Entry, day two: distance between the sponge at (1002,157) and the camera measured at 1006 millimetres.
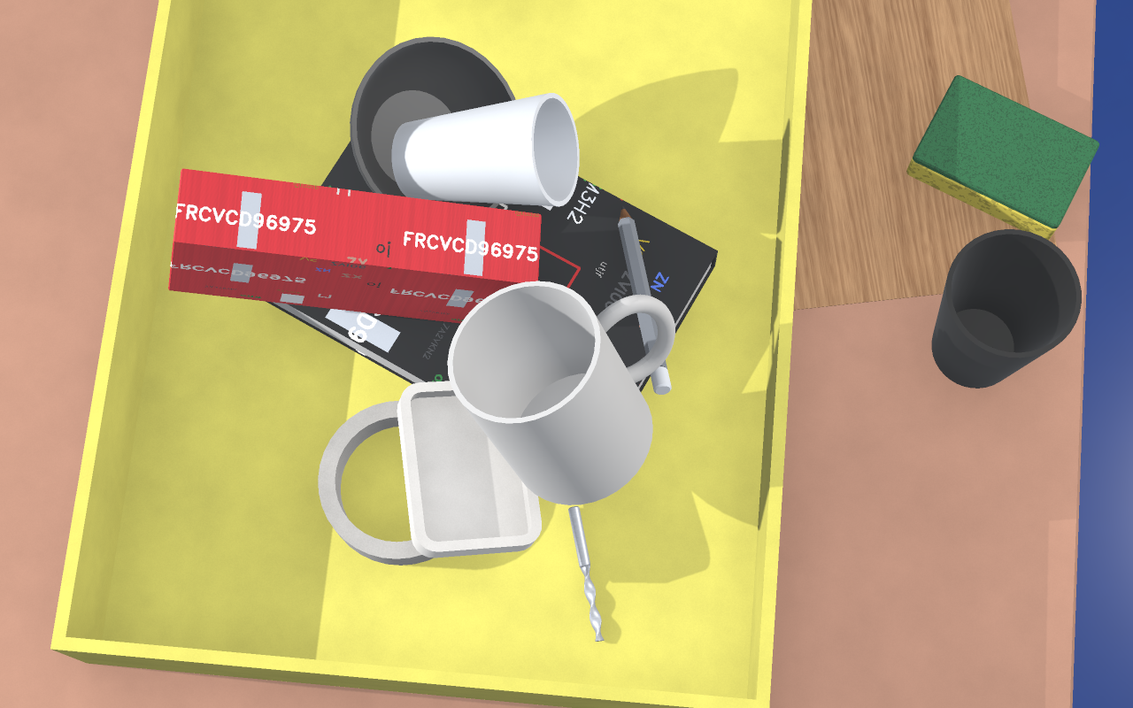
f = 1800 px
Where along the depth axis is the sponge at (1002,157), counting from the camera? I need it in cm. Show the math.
Depth = 100.6 cm (as stated)
No estimate is needed, so the answer is 100.6 cm.
